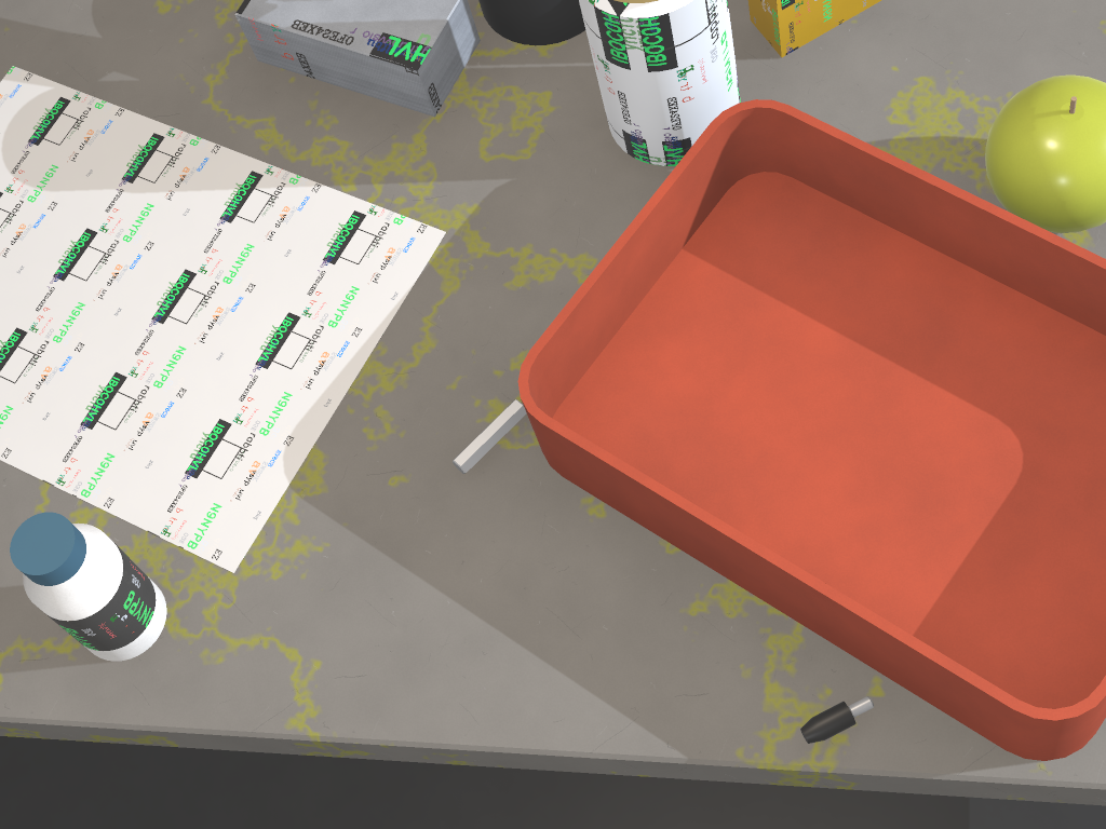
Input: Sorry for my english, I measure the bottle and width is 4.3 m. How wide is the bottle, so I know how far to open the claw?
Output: Roughly 4.3 centimetres. The 4.3 m figure must have the wrong number or unit.
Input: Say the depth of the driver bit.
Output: approx. 87.7 centimetres
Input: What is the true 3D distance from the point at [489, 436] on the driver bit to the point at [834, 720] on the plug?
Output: approx. 21.6 centimetres
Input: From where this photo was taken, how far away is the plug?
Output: approx. 78.4 centimetres
